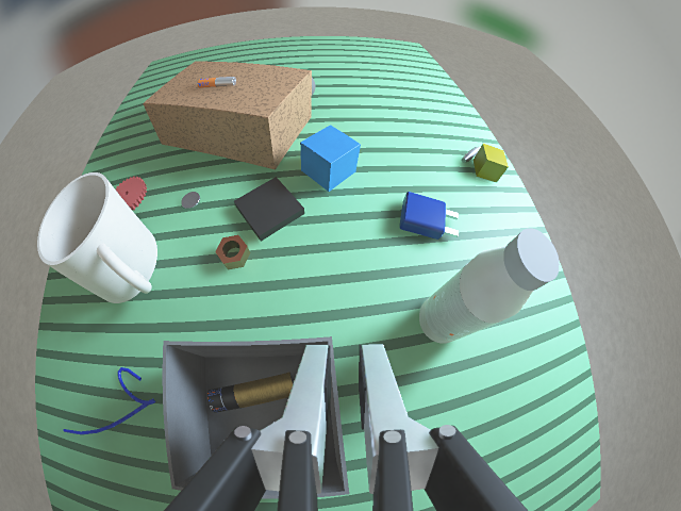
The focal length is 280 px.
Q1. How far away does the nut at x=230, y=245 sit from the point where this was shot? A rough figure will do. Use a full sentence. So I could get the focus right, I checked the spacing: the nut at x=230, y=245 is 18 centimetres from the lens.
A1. The camera depth at the nut at x=230, y=245 is 18 centimetres.

